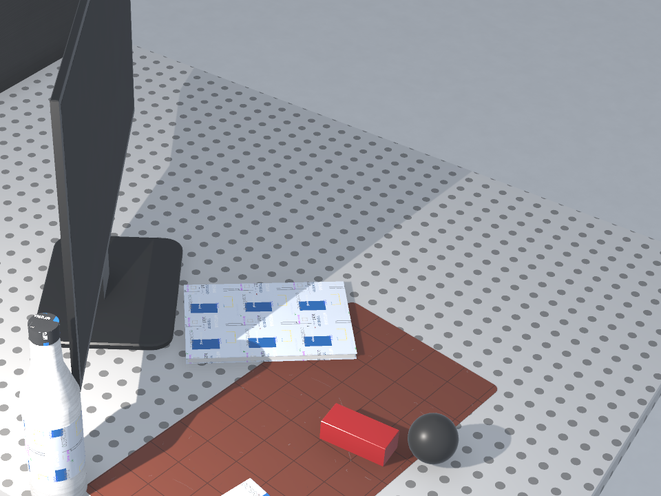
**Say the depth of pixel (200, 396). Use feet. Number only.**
5

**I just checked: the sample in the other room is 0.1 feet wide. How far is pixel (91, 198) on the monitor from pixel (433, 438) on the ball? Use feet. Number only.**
1.5

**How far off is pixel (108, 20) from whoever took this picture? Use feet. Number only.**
4.9

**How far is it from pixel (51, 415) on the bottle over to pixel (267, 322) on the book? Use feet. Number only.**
1.3

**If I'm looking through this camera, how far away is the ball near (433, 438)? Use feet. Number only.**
4.7

